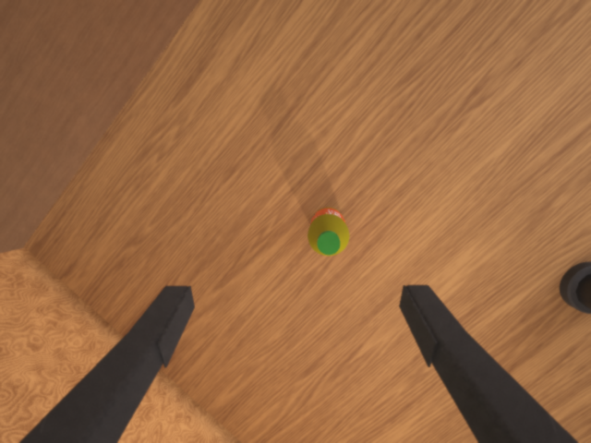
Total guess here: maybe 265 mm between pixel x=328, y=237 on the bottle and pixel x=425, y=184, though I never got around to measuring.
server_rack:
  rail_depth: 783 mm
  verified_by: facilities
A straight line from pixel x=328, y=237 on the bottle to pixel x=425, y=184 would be 250 mm long.
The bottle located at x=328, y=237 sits 364 mm from the camera.
